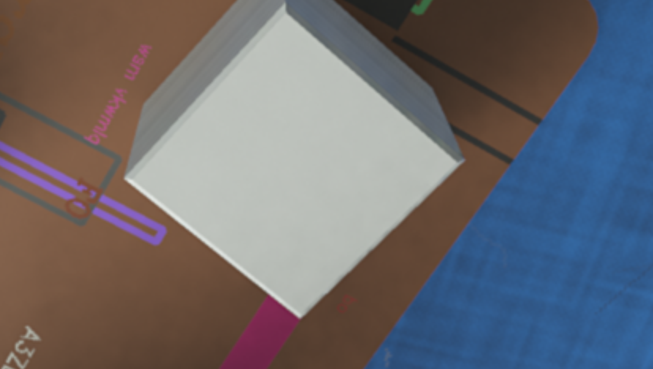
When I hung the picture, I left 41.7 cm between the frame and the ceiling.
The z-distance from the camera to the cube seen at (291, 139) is 20.6 cm.
